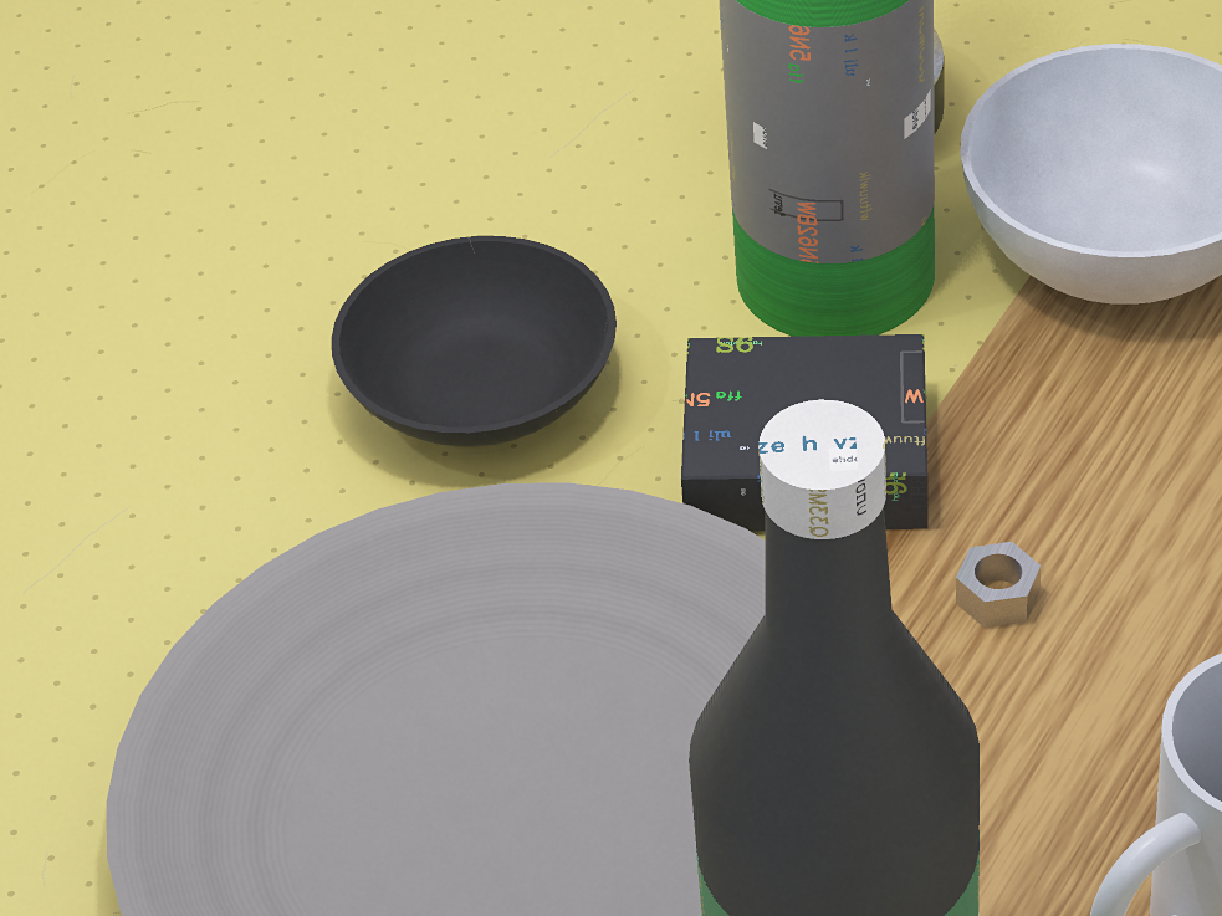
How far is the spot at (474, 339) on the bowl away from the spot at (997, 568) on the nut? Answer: Roughly 0.228 m in a straight line.
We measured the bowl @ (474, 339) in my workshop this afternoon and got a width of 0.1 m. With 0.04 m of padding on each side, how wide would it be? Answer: Going by the figure you gave, it's 0.18 m.
